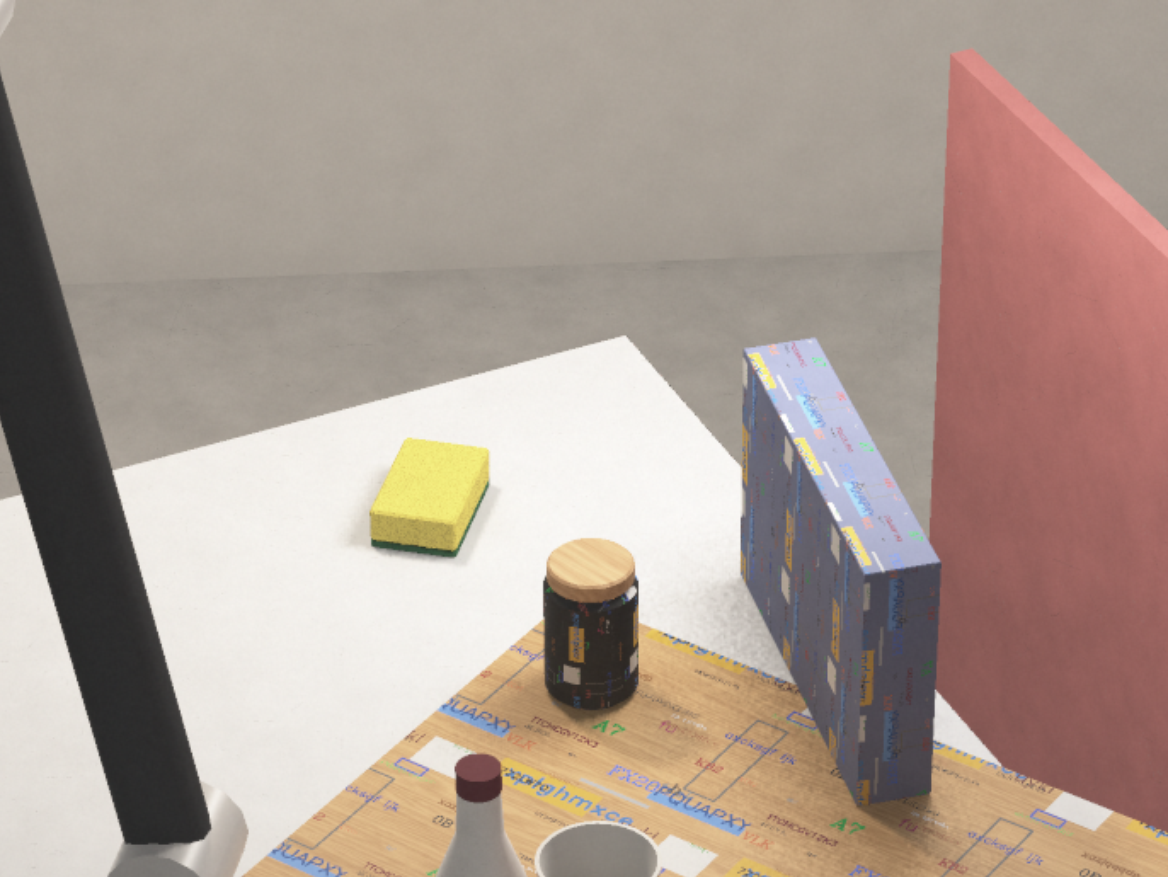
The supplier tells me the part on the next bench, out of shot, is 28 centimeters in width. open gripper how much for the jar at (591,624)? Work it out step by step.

Depth ≈ 355.0 cm
Edges: (543, 624), (637, 624)
Apparent size = 637 − 543 = 94 px
Focal length ≈ 4940 px
True size = depth × apparent size ÷ focal length = 355.0 × 94 ÷ 4940 = 6.8 cm
